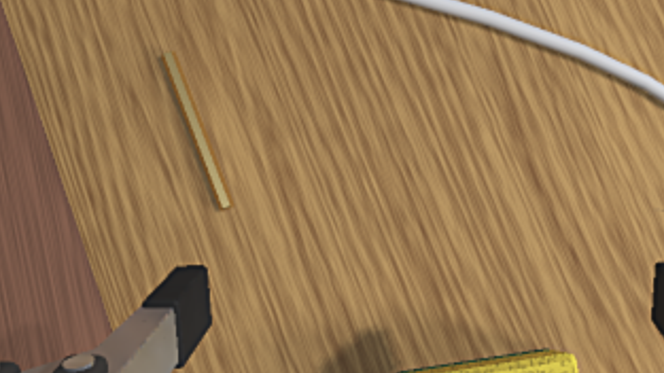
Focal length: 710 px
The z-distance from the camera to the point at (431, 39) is 26 cm.
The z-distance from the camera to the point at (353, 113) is 25 cm.
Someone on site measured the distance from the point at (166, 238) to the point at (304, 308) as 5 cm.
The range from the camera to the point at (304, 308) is 24 cm.
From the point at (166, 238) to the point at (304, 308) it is 5 cm.
